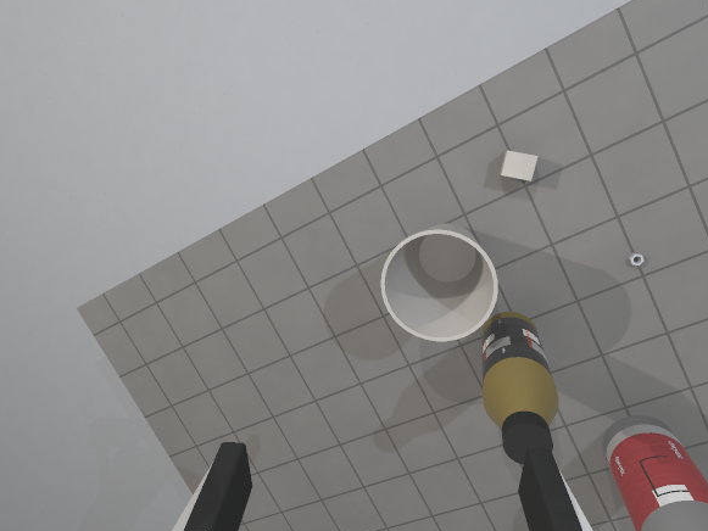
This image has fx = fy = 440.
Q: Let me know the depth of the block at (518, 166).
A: It's roughly 0.357m from the lens.
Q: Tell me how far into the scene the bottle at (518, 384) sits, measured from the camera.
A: 0.295m, roughly.
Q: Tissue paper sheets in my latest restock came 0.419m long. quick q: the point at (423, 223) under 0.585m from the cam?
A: Yes.
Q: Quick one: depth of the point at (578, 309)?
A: 0.393m.
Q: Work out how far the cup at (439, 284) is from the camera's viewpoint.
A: Close to 0.411m.
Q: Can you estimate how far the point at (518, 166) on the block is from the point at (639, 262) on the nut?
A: That's roughly 0.137m.
